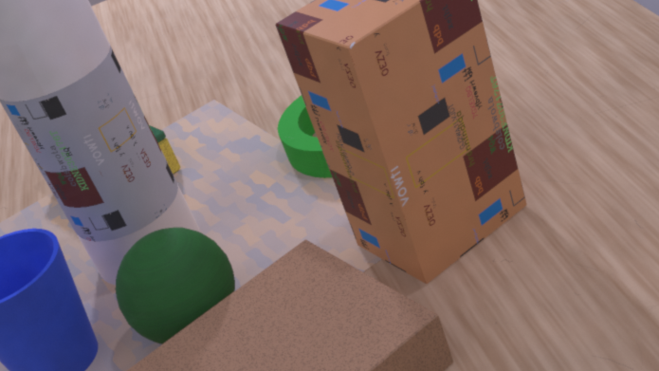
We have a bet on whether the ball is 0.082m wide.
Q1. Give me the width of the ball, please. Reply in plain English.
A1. The span of the ball from edge to edge is 0.067m.

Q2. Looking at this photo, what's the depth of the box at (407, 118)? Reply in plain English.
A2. The distance from the camera to the box at (407, 118) is 0.535m.

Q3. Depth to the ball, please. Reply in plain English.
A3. The z-distance from the camera to the ball is 0.562m.

